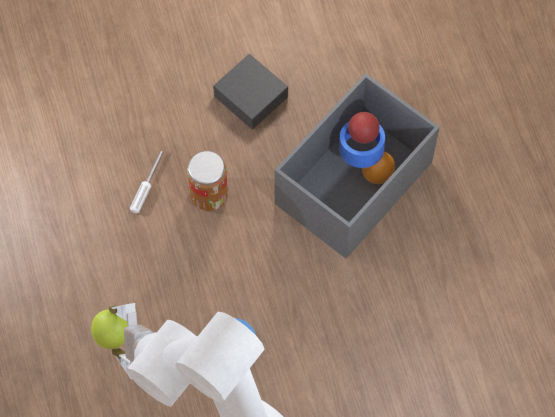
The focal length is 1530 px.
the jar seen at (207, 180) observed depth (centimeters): 319
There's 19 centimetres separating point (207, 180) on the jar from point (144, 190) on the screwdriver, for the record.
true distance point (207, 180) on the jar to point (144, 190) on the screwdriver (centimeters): 19
